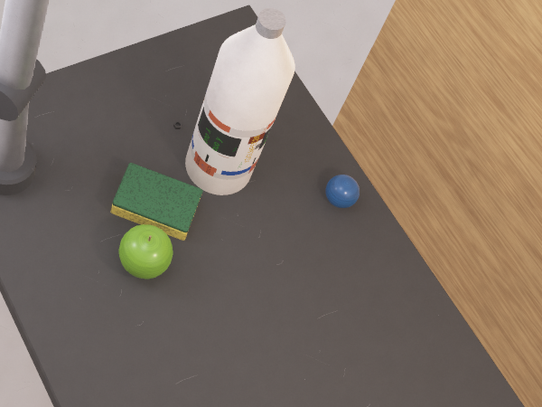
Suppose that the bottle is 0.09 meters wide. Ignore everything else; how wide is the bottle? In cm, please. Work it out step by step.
Physical size = 9.0 cm (from the question)
So the width is 9.0 cm.
